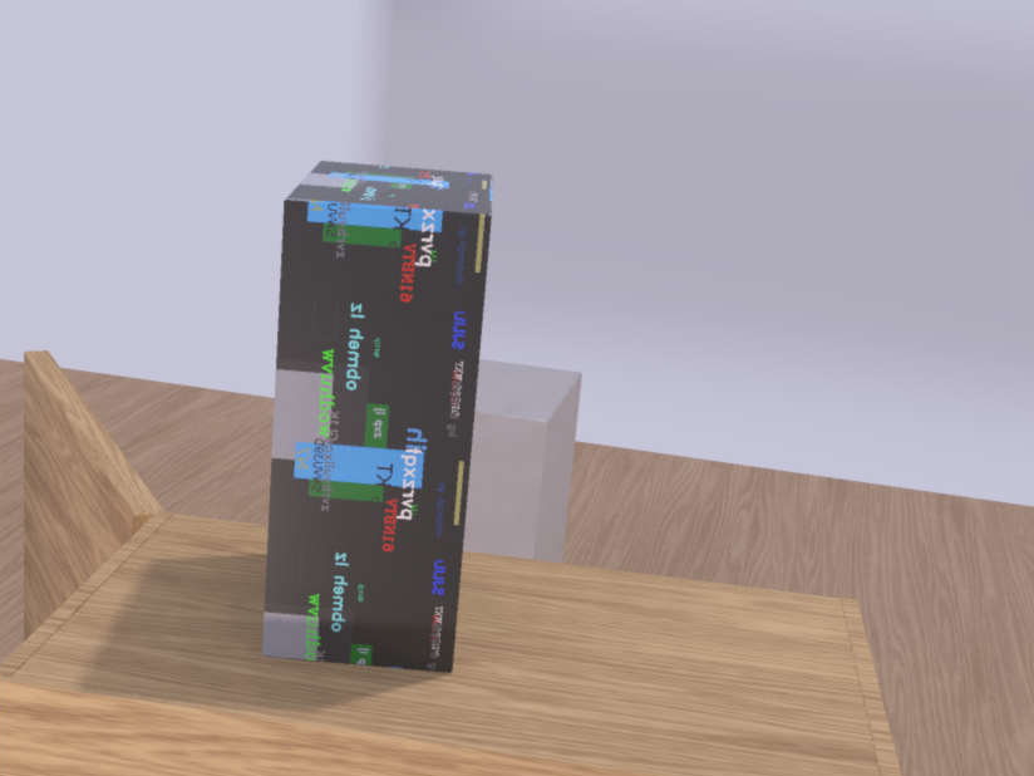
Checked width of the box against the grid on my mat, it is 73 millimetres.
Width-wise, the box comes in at 73 millimetres.
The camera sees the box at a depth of 580 millimetres.
